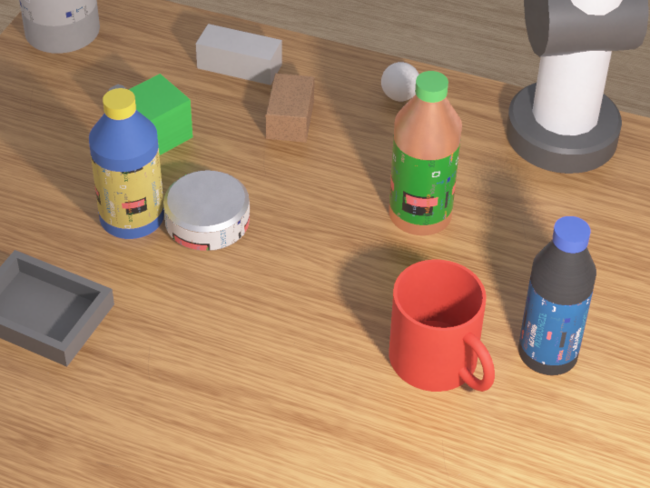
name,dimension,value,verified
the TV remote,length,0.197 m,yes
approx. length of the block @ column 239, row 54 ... 0.099 m
